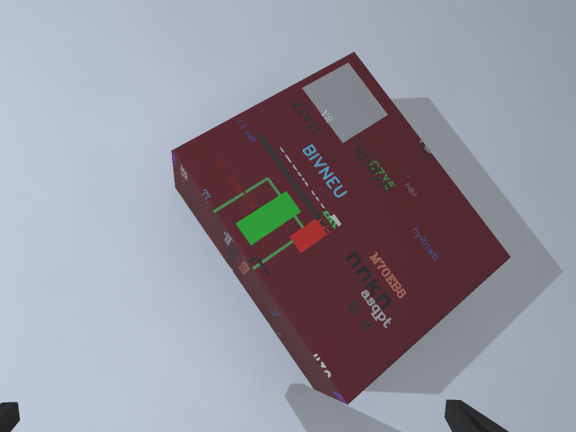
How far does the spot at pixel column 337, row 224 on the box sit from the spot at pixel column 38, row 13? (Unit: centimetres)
18.4
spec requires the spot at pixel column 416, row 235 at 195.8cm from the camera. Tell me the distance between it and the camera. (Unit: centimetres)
17.4
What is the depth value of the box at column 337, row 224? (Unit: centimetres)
16.8
